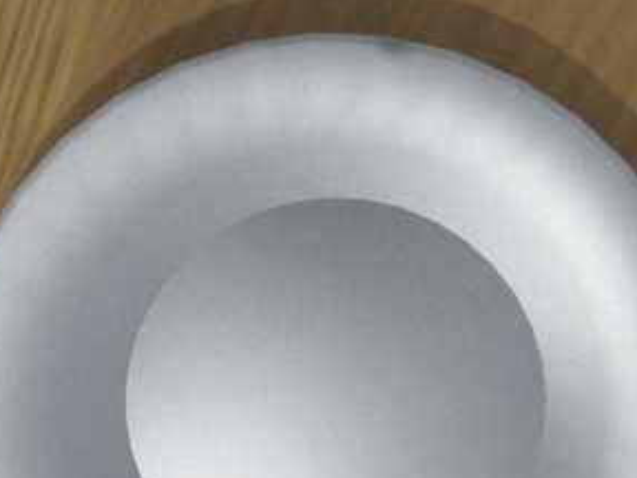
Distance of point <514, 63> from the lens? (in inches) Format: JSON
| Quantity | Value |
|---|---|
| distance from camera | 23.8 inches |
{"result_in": 23.8}
